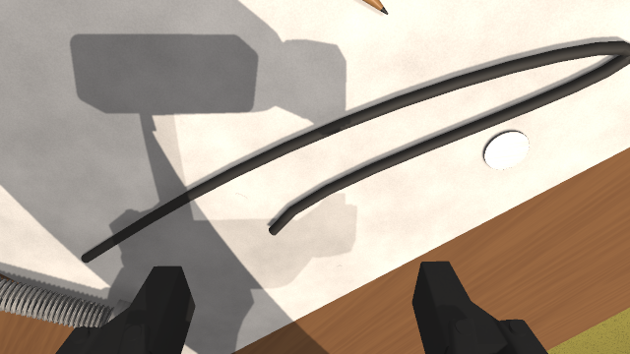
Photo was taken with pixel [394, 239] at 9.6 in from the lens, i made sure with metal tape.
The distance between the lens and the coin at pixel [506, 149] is 8 in.
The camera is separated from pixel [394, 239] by 9.6 in.
